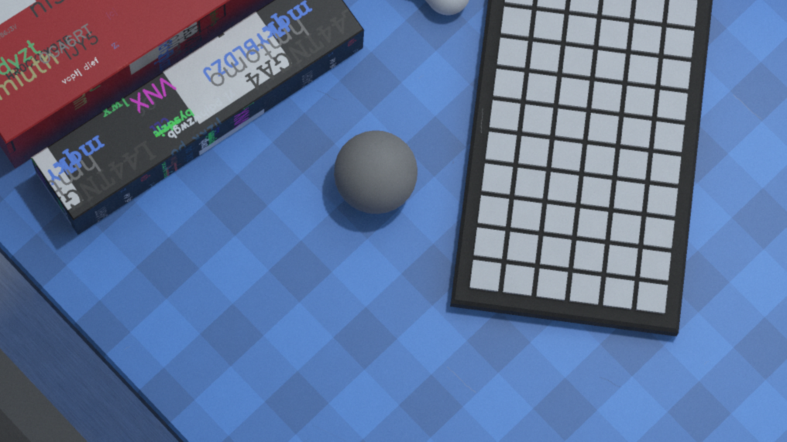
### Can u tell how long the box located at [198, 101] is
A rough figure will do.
0.2 m.

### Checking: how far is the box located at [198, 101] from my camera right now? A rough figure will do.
1.7 m.

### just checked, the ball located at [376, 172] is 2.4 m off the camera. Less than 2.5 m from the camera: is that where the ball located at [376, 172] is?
Yes.

